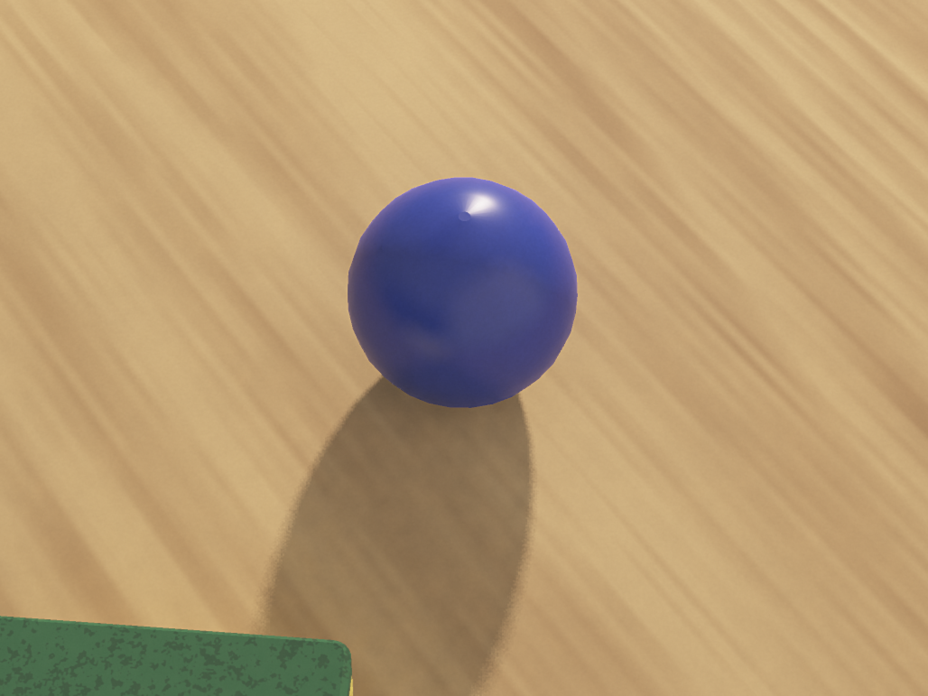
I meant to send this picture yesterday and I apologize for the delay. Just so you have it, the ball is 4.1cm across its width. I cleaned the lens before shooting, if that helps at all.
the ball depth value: 35.2cm
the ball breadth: 4.1cm
